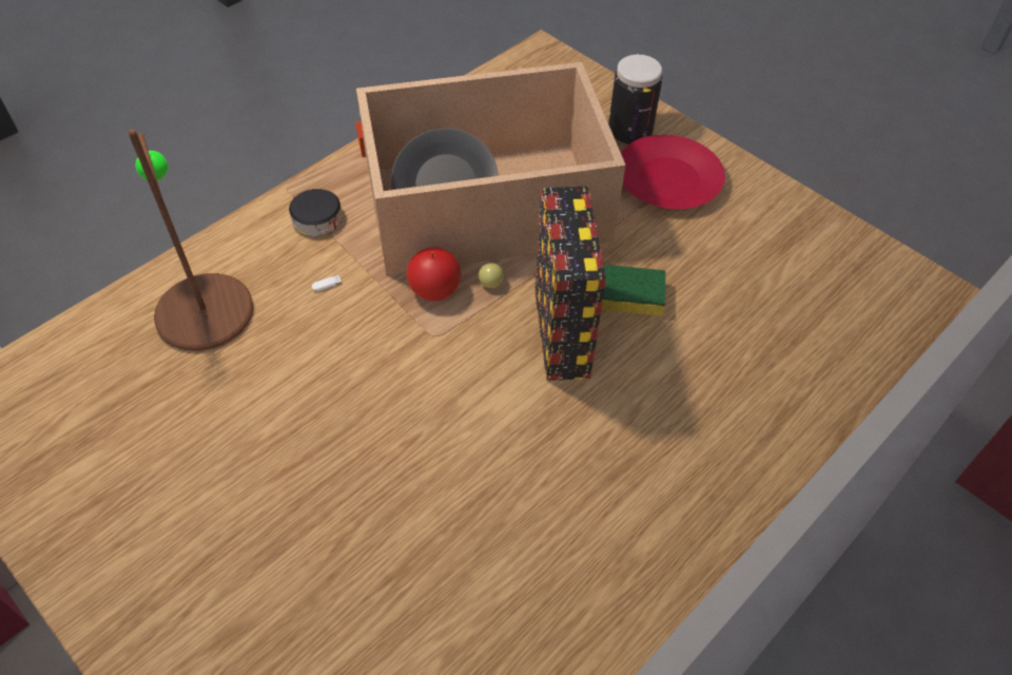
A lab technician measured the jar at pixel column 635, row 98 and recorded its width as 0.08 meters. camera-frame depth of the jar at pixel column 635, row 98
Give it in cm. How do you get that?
Real size ≈ 8.0 cm (as stated)
Edges: (612, 96), (658, 102)
Size in pixels = √((658 - 612)² + (102 - 96)²) = 46 px
Focal length ≈ 900 px
Distance from the camera = focal length × real size / size in pixels = 900 × 8.0 / 46 = 156.5 cm
